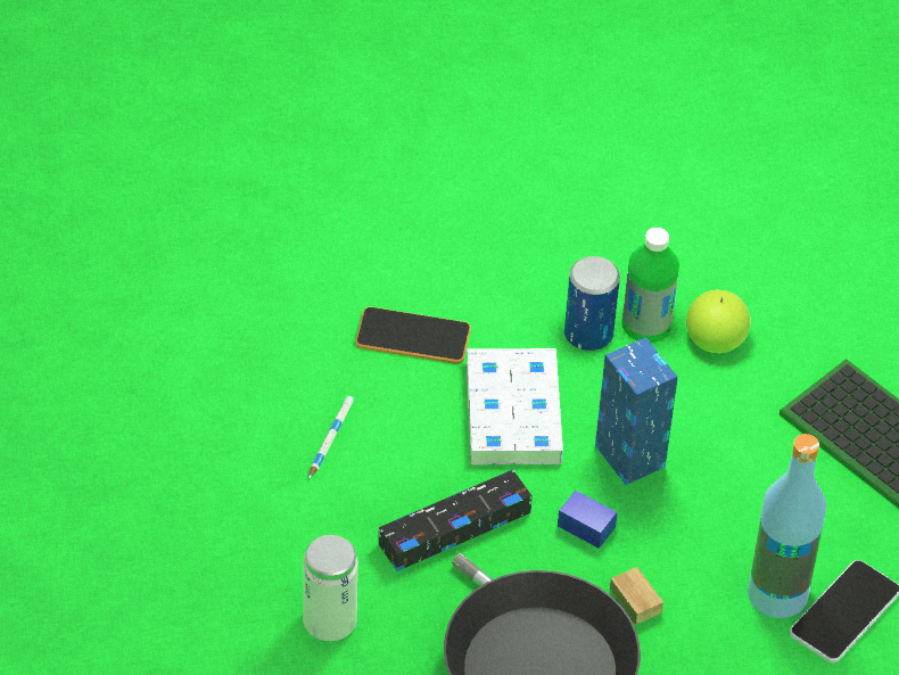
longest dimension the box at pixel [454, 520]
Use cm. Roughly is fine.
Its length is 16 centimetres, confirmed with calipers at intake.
16

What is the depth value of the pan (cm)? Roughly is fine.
321

